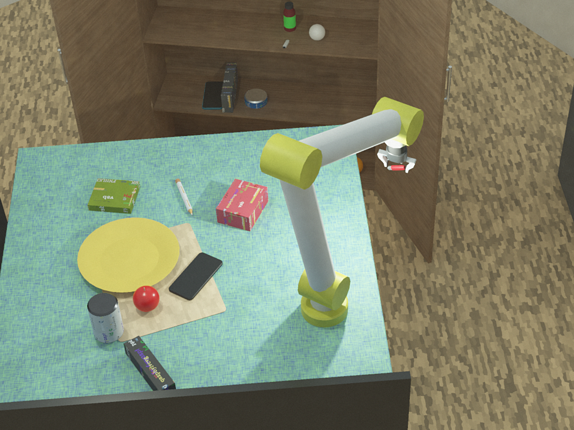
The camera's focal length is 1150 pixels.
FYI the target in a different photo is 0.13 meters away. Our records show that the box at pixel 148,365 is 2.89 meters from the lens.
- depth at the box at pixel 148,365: 2.89 meters
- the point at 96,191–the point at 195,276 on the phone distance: 0.46 meters
